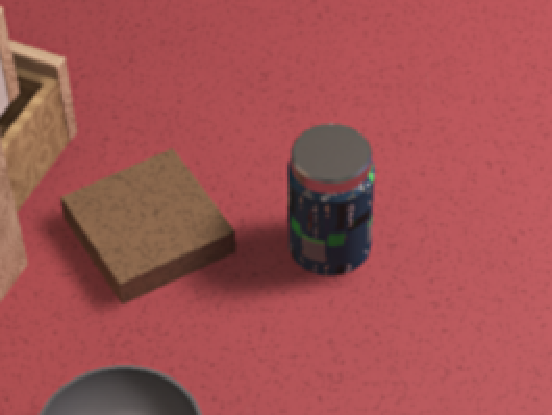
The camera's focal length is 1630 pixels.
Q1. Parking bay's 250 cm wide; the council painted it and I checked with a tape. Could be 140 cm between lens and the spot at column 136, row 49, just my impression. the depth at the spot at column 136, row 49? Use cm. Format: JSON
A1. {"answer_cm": 144.4}

